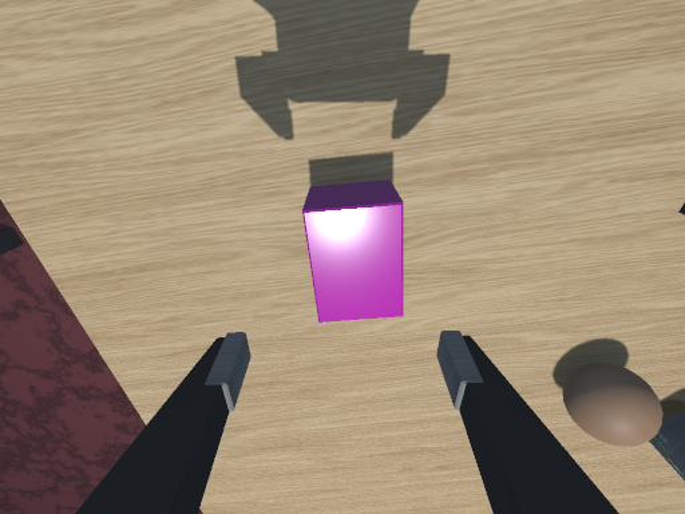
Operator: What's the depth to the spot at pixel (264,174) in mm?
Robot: 222
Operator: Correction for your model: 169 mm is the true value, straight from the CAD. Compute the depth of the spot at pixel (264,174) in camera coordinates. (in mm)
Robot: 169
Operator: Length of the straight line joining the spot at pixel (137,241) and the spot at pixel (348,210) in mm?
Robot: 133
